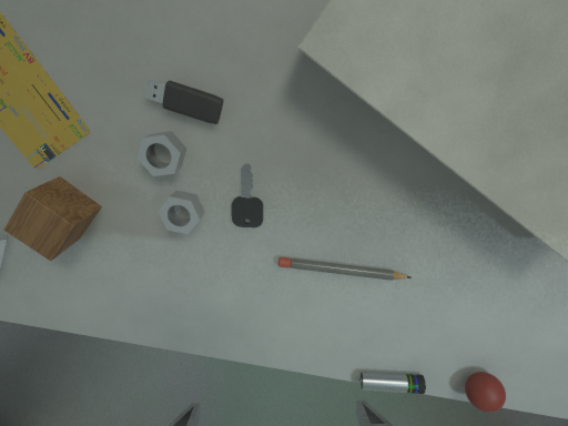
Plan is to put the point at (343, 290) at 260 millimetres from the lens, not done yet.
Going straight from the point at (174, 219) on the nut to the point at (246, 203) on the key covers 53 millimetres.
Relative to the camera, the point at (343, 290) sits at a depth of 284 millimetres.
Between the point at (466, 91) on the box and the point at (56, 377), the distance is 1642 millimetres.
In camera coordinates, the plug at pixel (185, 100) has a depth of 230 millimetres.
